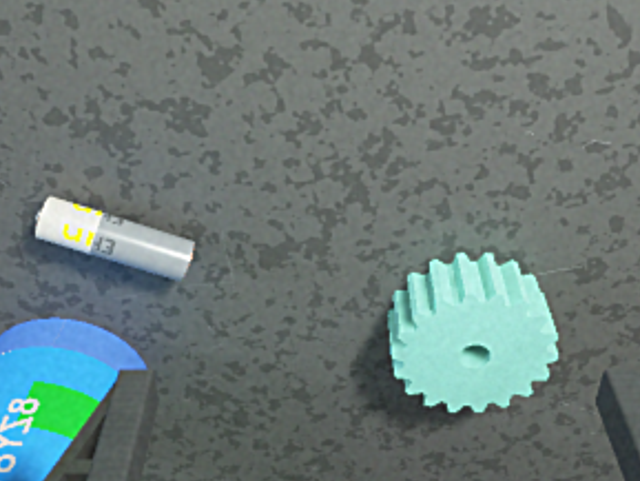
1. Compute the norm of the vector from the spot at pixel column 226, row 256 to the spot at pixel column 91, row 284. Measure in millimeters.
52
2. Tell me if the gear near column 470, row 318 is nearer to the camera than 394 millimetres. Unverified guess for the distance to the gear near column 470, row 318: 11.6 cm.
Yes
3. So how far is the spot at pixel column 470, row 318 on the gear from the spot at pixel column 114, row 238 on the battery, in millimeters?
120
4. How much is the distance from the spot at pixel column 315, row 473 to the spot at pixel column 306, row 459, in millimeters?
10
